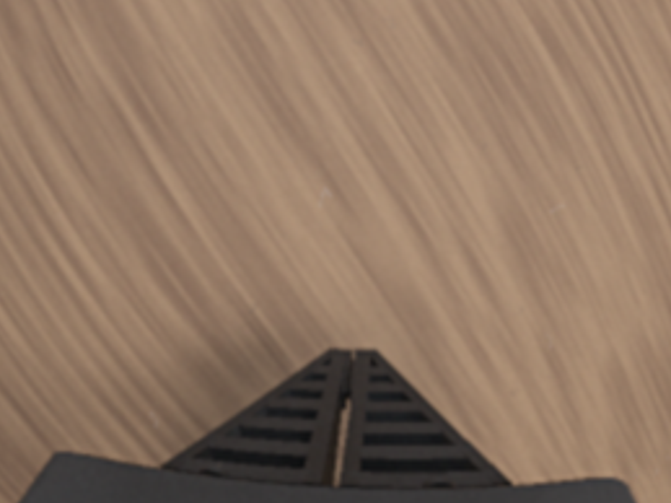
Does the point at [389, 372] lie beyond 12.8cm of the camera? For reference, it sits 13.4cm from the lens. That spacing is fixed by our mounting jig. yes
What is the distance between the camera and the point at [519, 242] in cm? It's 19.9cm away.
